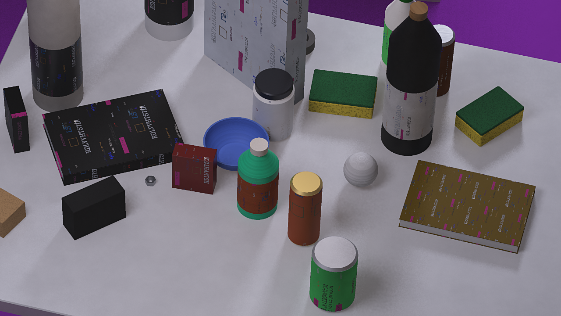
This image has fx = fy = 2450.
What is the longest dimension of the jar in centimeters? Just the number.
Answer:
13
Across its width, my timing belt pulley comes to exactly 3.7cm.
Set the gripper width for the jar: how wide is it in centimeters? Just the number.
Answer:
7
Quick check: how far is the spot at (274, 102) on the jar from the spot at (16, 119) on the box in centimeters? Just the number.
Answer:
43
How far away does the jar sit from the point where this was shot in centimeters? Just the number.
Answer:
413
